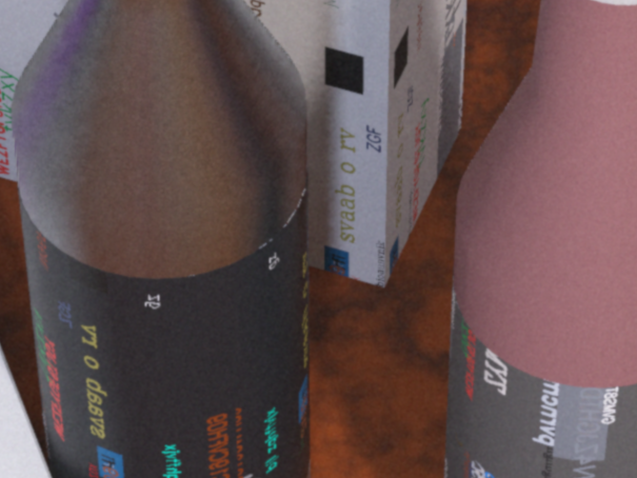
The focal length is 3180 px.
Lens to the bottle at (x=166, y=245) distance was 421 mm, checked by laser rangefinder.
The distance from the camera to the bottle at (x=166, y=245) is 421 mm.
